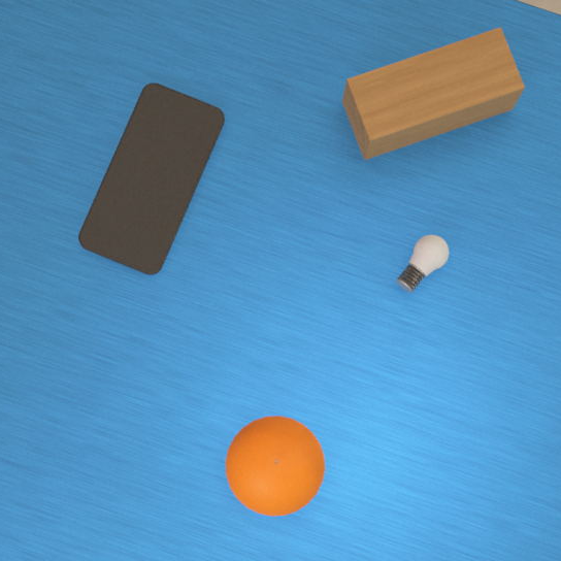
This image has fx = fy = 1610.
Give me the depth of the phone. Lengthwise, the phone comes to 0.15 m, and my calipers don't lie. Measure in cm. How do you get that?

Physical size ≈ 15.0 cm (given)
Edges: (115, 261), (187, 95)
Apparent size = √((187 - 115)² + (261 - 95)²) = 181 px
Depth = focal length · physical size / apparent size = 1610 · 15.0 / 181 = 133.4 cm
